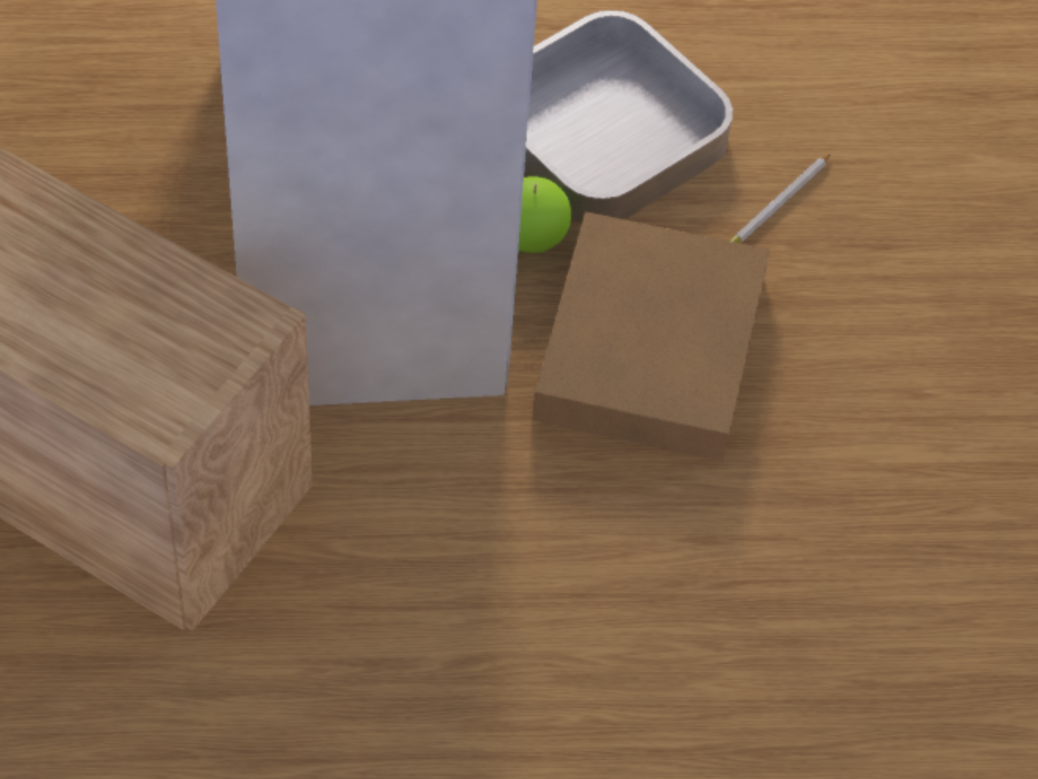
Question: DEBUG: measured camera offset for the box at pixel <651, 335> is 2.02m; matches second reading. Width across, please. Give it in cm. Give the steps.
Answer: Distance from the camera ≈ 202.0 cm, as given
Endpoints: (556, 314), (745, 355)
Apparent size = √((745 − 556)² + (355 − 314)²) = 193 px
Focal length ≈ 2440 px
Physical size = distance from the camera × apparent size ÷ focal length = 202.0 × 193 ÷ 2440 = 16.0 cm
